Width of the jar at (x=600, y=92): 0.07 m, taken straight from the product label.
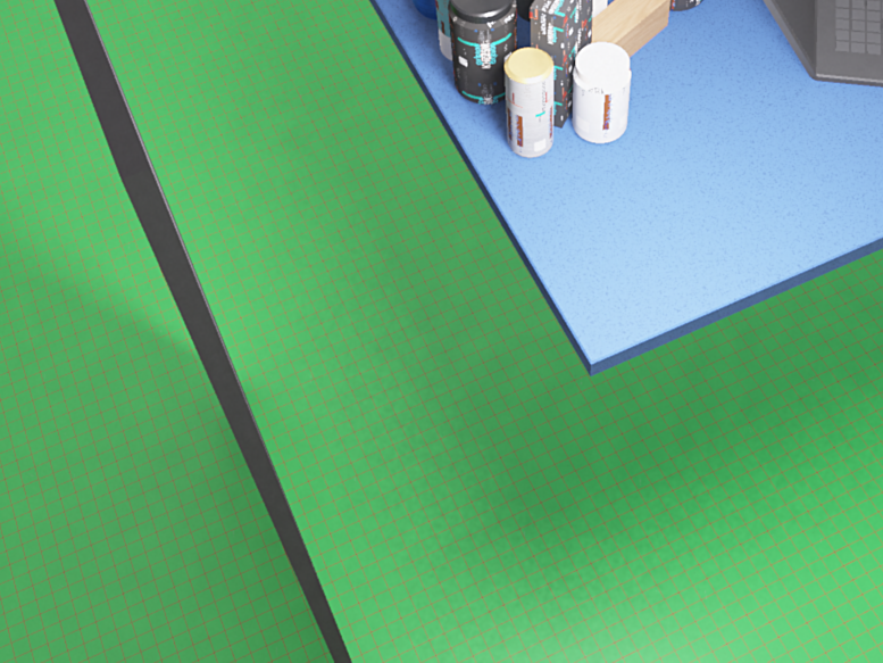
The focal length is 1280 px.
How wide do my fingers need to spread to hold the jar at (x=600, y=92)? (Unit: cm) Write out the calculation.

Actual size: about 7.0 cm (as stated)
So the width is 7.0 cm.
